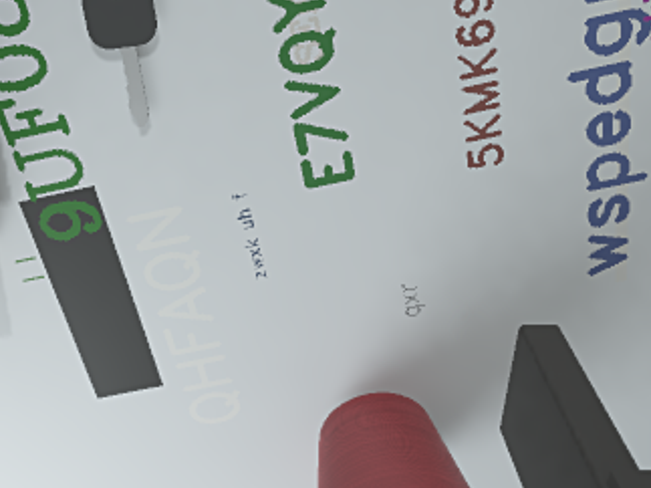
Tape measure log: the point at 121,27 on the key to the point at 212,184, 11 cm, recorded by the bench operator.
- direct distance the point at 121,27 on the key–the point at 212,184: 11 cm
